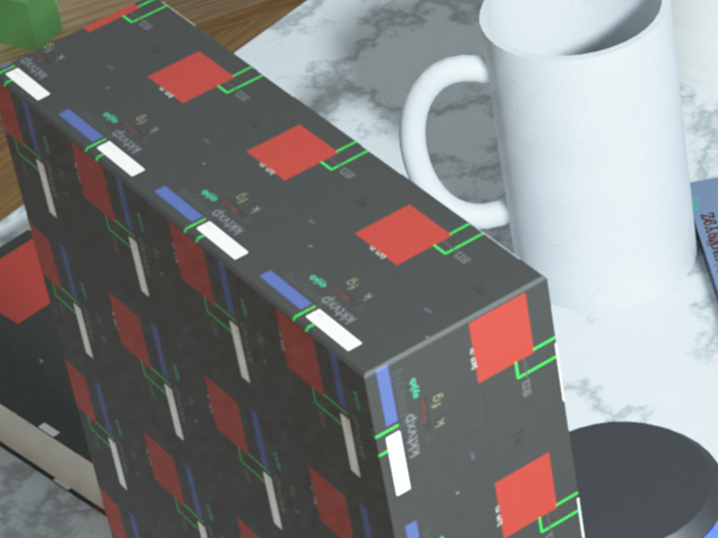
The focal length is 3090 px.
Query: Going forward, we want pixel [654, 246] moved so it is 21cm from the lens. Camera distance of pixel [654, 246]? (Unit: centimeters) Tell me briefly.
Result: I'd estimate 116cm.
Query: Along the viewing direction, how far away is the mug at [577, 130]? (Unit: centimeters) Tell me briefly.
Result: 112cm or so.
